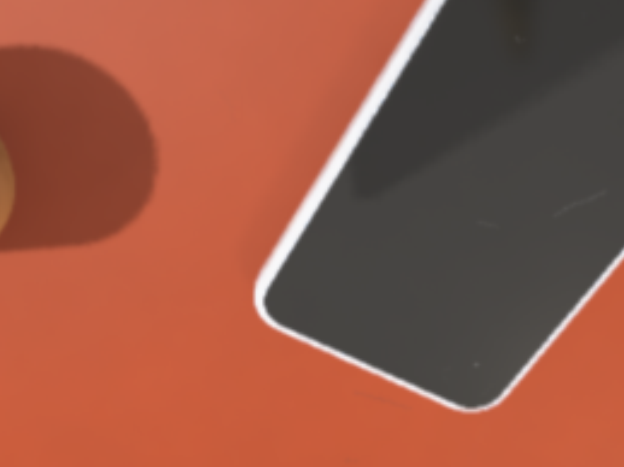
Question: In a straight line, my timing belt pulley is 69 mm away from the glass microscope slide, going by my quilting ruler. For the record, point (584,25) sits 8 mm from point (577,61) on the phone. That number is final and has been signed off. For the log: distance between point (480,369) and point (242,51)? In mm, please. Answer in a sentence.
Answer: Point (480,369) and point (242,51) are 104 mm apart.

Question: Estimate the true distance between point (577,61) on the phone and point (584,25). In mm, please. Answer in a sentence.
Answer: The straight-line distance between point (577,61) on the phone and point (584,25) is 8 mm.

